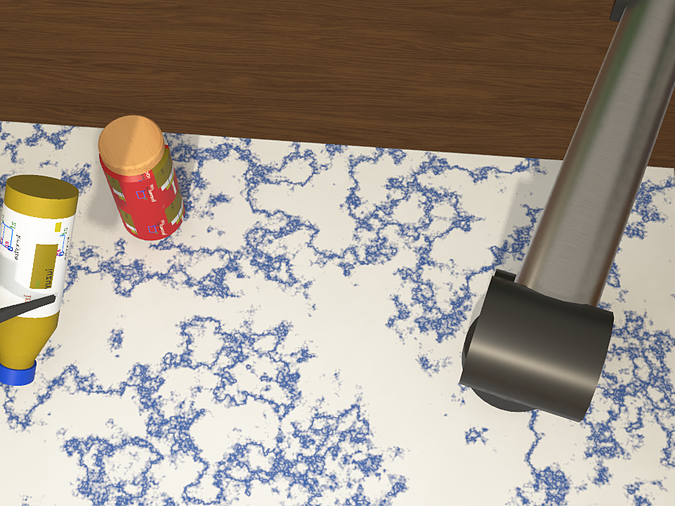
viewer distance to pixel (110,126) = 96 cm
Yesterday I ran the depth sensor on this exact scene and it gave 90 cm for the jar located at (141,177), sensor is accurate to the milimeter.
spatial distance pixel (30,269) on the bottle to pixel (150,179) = 21 cm
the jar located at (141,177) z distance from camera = 90 cm
